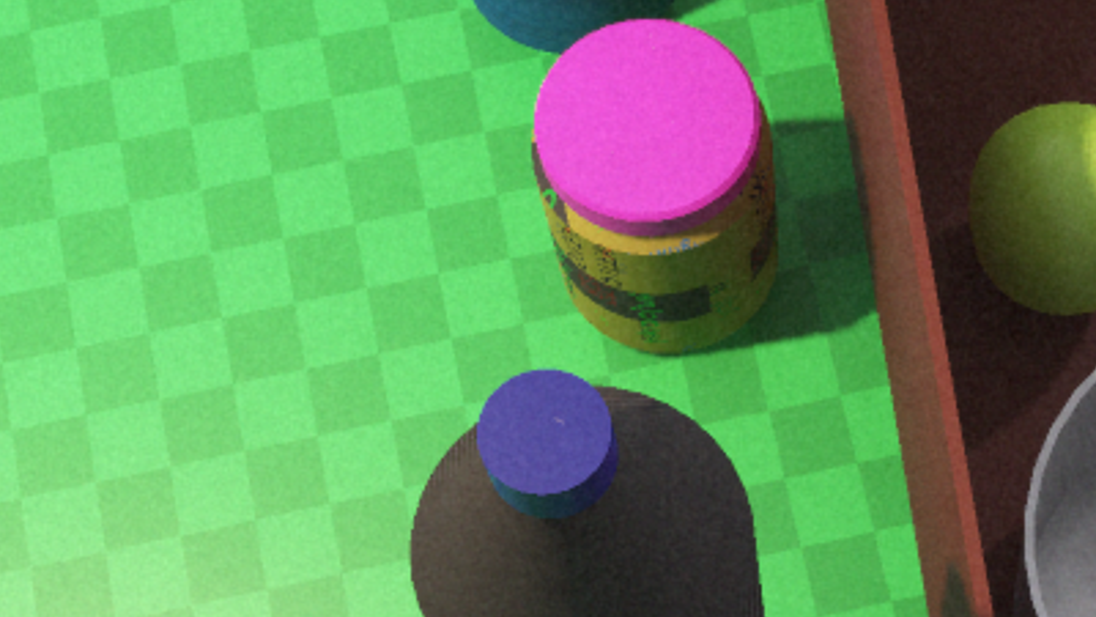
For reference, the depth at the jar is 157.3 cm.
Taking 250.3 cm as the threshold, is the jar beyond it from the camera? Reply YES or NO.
NO.
